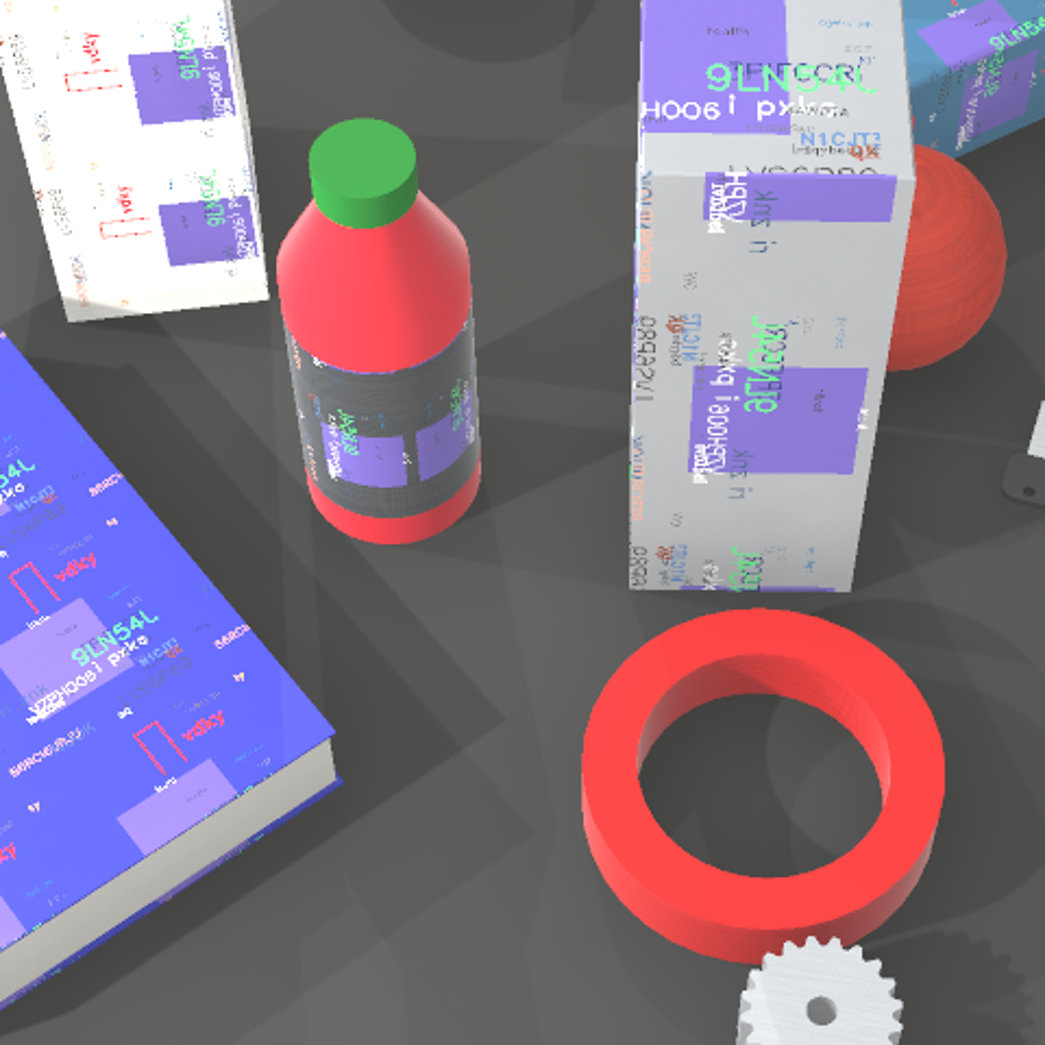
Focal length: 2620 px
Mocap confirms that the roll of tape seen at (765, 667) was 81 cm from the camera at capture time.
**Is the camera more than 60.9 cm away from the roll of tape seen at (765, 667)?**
yes

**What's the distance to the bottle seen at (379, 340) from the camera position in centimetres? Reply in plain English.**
The scene depth at the bottle seen at (379, 340) is 76.1 cm.

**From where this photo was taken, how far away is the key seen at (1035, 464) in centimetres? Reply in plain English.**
The camera is separated from the key seen at (1035, 464) by 87.3 cm.

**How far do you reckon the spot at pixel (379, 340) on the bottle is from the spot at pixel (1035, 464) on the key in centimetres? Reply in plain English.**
A straight line from the spot at pixel (379, 340) on the bottle to the spot at pixel (1035, 464) on the key would be 23.6 cm long.

